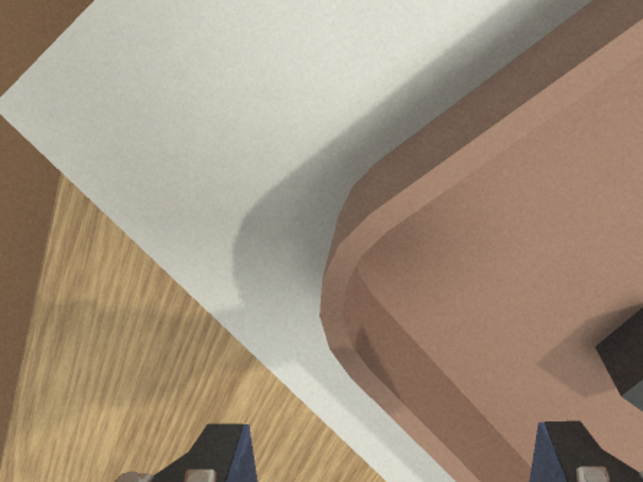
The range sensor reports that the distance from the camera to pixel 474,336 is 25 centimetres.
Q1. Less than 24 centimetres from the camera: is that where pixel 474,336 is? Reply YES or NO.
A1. NO.

